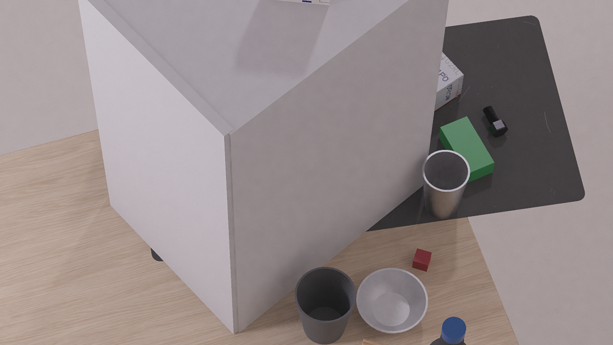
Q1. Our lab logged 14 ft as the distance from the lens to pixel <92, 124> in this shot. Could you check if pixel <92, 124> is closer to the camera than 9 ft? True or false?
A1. False

